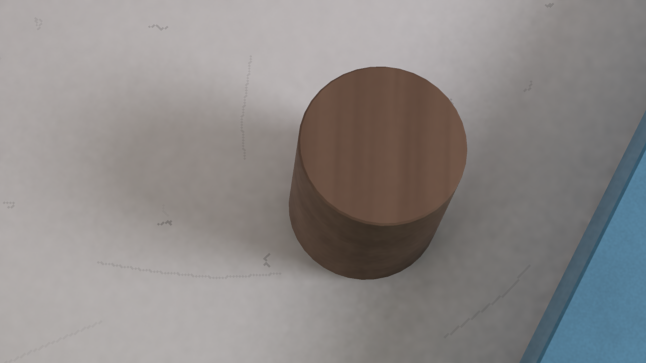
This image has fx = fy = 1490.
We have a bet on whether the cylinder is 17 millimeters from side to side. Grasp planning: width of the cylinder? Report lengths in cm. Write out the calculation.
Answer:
Depth ≈ 37.0 cm
Edge pixels: (295, 161), (457, 185)
Apparent size = √((457 − 295)² + (185 − 161)²) = 164 px
Real size = depth × apparent size / focal length = 37.0 × 164 / 1490 = 4.1 cm
